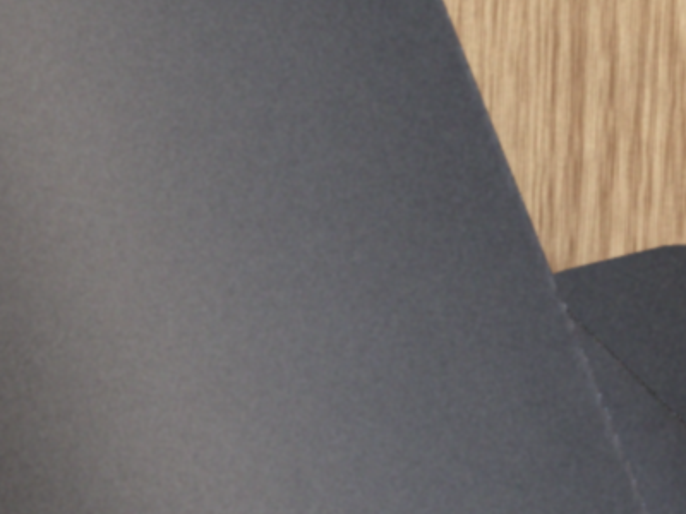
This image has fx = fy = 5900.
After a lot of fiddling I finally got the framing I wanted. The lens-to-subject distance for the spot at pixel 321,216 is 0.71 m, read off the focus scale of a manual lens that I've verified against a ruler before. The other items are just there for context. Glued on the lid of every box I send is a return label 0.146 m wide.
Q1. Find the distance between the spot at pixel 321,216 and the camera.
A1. 0.71 m, as you mentioned.

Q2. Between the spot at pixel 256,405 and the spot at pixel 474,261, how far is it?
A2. It comes to 0.039 m.

